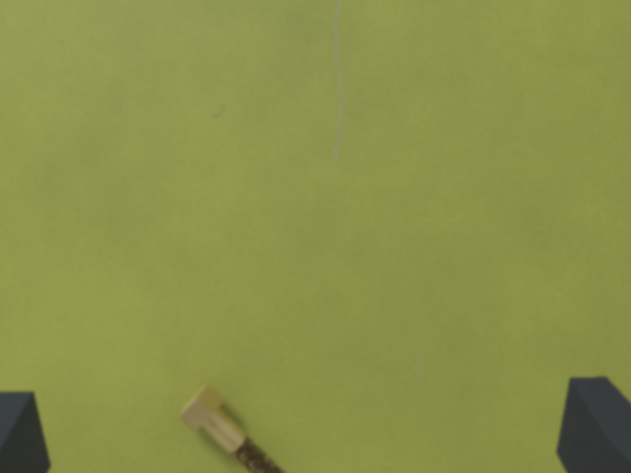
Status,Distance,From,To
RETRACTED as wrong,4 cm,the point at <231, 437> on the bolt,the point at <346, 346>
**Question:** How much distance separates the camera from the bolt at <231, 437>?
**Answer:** 14.8 cm

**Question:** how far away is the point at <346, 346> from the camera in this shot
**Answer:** 15.2 cm

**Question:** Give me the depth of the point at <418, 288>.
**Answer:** 15 cm

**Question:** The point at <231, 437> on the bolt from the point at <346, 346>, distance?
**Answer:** 3.3 cm

